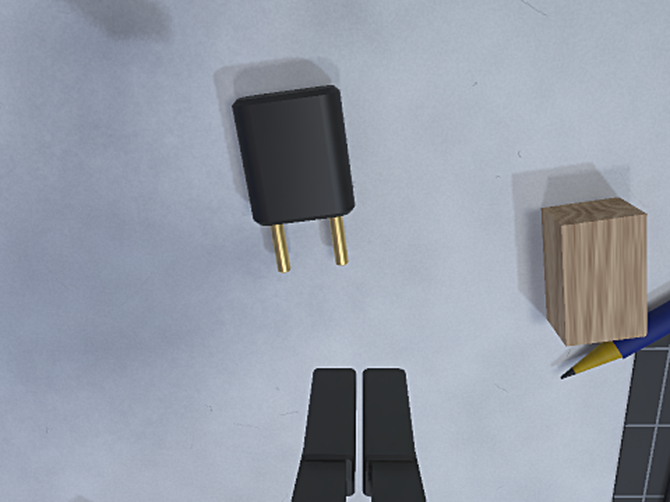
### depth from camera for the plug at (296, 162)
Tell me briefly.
The camera is 188 millimetres from the plug at (296, 162).

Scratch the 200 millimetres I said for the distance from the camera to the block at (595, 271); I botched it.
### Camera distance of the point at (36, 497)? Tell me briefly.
Roughly 249 millimetres from the viewpoint.

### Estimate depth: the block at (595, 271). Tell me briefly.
It's roughly 192 millimetres from the lens.

